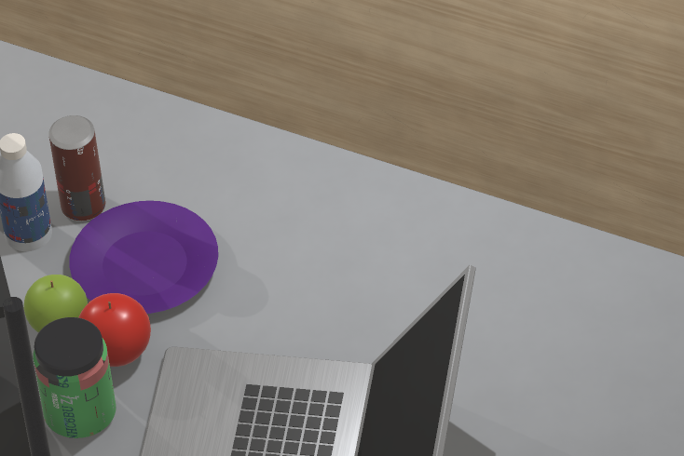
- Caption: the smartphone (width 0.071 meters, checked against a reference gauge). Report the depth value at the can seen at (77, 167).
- 4.52 meters.
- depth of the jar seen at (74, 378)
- 4.3 meters.
